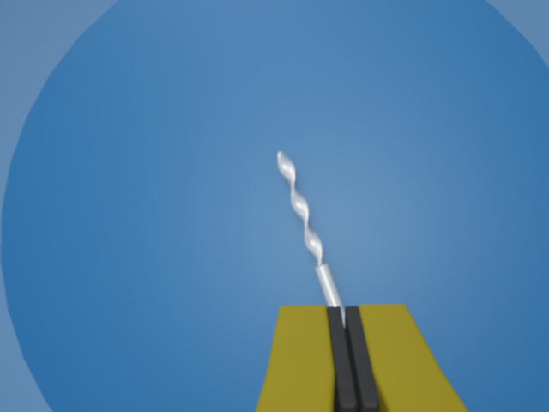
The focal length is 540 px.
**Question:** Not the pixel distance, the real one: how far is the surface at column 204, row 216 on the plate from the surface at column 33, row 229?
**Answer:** roughly 0.046 metres

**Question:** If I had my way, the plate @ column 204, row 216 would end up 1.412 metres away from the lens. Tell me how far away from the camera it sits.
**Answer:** It's 0.133 metres away.

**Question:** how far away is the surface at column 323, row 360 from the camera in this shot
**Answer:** The surface at column 323, row 360 sits about 0.085 metres away.

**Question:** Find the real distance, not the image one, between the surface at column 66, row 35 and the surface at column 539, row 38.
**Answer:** Around 0.117 metres, point to point.

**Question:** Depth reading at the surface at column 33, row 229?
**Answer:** That's 0.139 metres.

